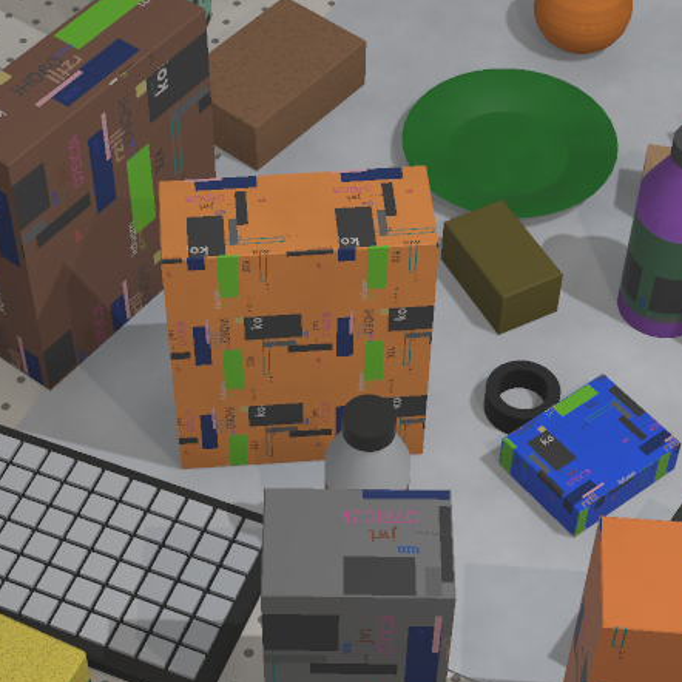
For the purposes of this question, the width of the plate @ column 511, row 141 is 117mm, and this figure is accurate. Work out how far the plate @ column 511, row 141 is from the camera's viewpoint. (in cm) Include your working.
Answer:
Actual size ~ 11.7 cm (given)
Endpoints: (402, 127), (617, 155)
Size in pixels = sqrt((617 - 402)**2 + (155 - 127)**2) = 217 px
Focal length ~ 1770 px
Depth = focal length * actual size / size in pixels = 1770 * 11.7 / 217 = 95.4 cm
